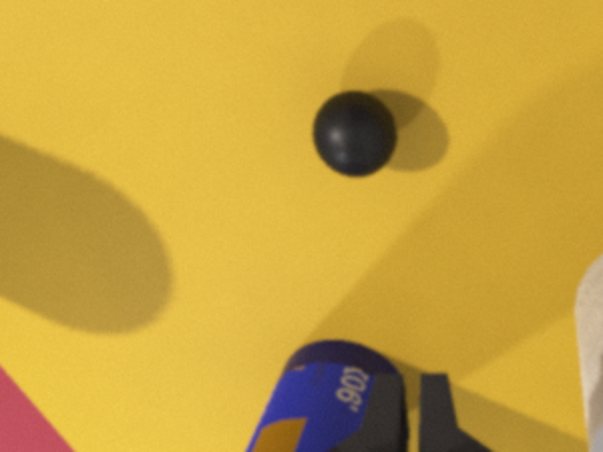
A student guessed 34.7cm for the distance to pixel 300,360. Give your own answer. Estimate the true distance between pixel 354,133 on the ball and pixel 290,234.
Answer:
About 6.3cm
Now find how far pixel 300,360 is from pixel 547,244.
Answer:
About 10.6cm
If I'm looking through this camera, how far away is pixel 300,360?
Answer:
About 26.5cm
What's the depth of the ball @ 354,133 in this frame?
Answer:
About 19.8cm
